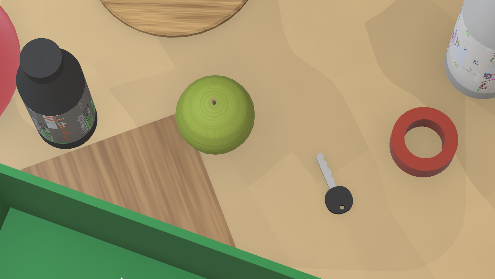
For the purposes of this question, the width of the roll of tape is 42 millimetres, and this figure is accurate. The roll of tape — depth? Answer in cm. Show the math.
Actual size = 4.2 cm (from the question)
Opposite edges: (392, 129), (454, 154)
Apparent size = √((454 - 392)² + (154 - 129)²) = 67 px
Focal length ≈ 1450 px
Depth = focal length · actual size / apparent size = 1450 · 4.2 / 67 = 90.9 cm
